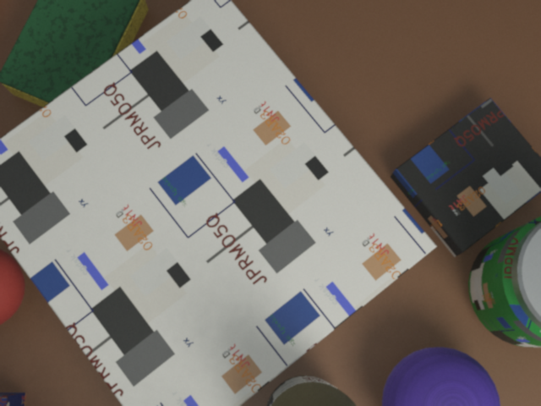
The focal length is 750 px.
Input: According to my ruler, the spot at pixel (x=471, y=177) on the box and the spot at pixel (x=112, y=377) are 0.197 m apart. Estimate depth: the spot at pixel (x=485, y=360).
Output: 0.377 m
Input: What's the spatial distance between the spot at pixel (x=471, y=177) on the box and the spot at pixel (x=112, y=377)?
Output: 0.197 m
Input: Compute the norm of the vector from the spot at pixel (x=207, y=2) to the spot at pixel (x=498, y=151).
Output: 0.162 m
